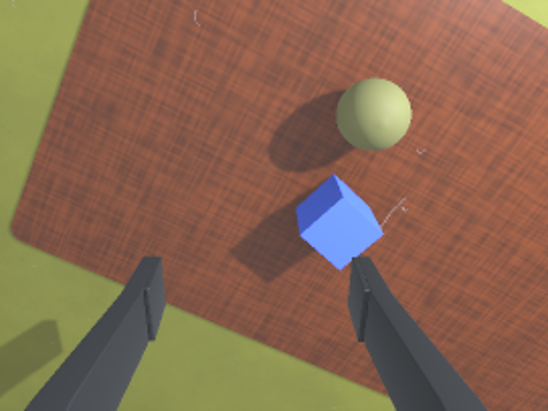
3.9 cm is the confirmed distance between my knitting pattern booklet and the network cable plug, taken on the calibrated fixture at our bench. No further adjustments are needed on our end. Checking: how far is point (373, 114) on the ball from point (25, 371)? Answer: 32.7 cm.
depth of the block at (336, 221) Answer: 24 cm.
